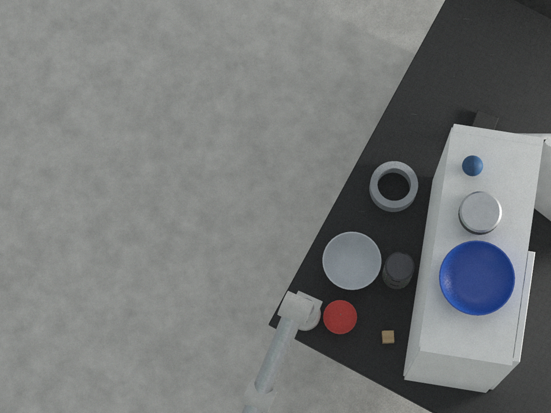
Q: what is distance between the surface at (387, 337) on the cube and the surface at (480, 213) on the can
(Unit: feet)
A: 2 feet.
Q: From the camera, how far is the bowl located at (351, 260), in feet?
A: 15 feet.
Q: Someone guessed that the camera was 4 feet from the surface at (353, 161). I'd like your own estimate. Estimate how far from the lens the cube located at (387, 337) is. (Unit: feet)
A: 15 feet.
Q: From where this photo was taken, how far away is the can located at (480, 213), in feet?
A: 13 feet.
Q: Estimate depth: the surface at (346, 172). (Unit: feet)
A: 18 feet.
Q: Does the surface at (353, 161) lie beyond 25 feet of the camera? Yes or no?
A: No.
